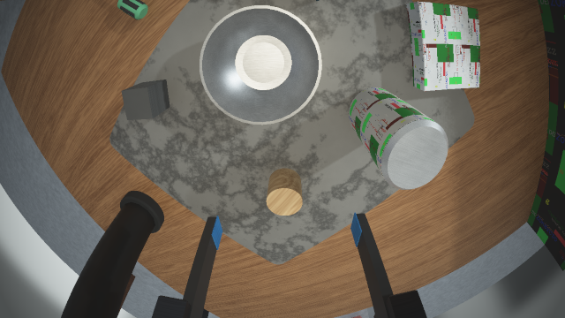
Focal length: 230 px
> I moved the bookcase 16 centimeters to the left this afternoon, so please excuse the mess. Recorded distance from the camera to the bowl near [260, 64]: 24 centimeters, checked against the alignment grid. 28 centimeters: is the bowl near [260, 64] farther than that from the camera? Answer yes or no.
No
